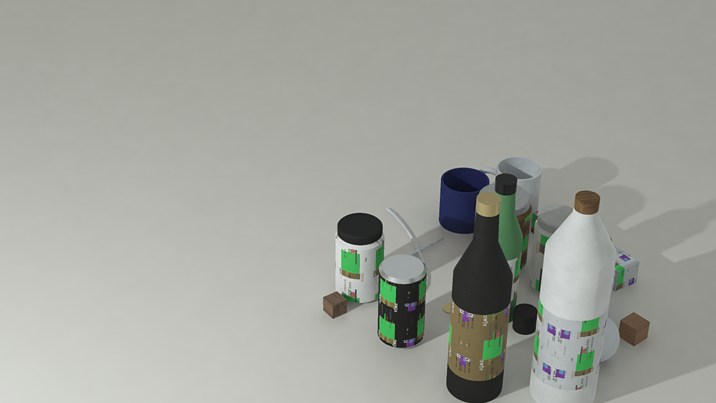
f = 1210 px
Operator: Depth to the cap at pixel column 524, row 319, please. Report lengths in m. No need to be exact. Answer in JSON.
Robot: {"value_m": 1.7}
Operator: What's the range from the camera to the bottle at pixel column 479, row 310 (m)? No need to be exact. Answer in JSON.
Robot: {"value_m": 1.5}
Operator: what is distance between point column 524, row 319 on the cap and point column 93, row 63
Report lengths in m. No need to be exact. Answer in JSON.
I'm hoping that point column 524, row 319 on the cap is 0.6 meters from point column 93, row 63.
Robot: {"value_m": 1.1}
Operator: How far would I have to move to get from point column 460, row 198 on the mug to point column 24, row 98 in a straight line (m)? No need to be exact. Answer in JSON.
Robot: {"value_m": 0.9}
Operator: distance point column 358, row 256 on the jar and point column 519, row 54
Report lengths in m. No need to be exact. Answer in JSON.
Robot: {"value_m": 0.9}
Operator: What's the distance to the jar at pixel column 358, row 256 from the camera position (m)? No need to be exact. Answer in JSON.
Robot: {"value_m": 1.7}
